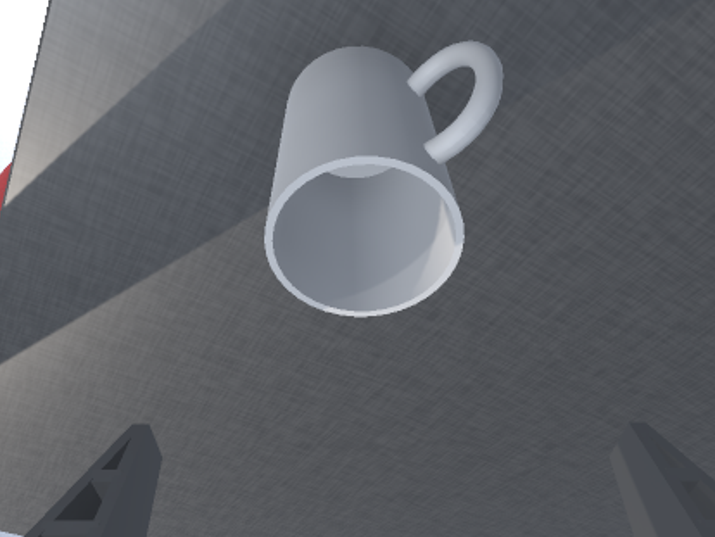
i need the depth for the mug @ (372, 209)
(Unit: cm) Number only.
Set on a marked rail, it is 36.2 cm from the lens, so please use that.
36.2
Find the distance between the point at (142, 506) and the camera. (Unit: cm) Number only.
14.7
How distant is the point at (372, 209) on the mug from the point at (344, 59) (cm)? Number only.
9.5
